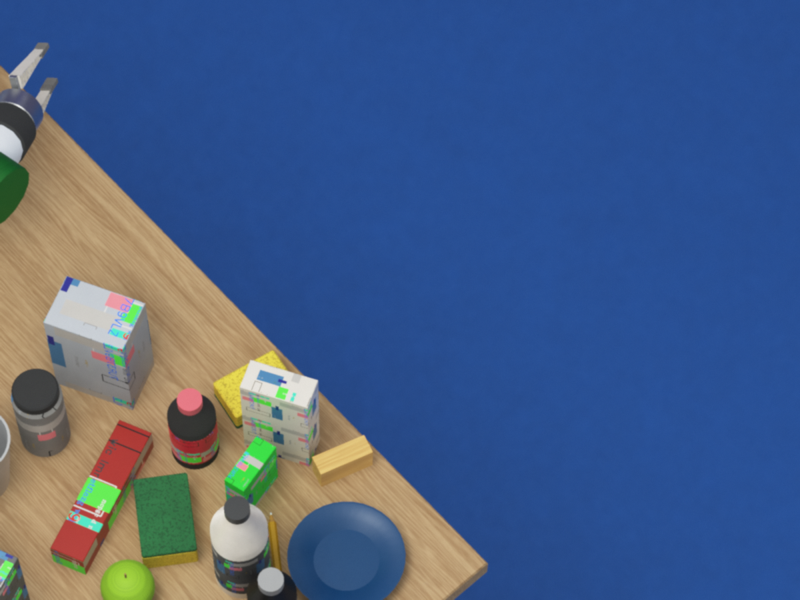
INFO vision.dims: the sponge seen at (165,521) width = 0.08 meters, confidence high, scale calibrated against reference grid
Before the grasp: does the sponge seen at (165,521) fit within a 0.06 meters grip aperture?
No
